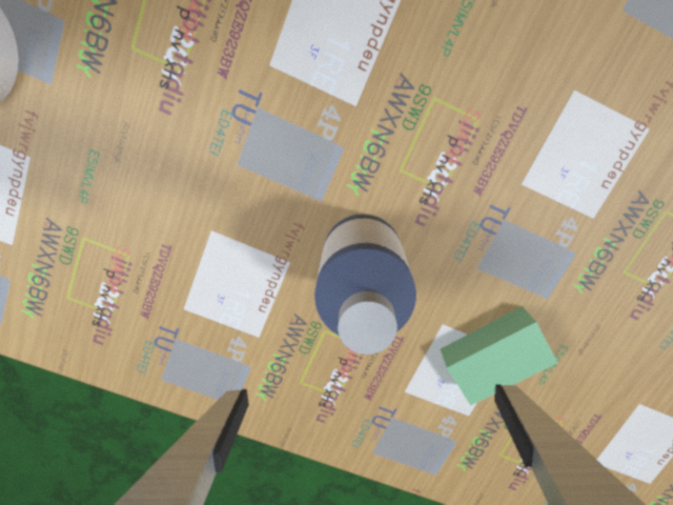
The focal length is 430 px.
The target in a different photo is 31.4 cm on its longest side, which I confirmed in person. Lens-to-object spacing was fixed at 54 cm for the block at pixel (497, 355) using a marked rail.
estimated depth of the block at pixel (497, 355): 54 cm
